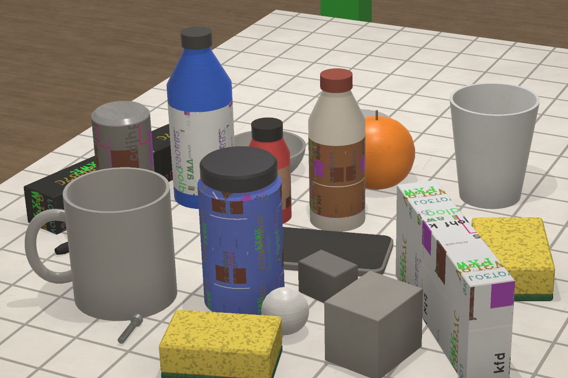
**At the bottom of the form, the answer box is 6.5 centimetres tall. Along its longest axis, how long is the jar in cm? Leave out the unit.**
14

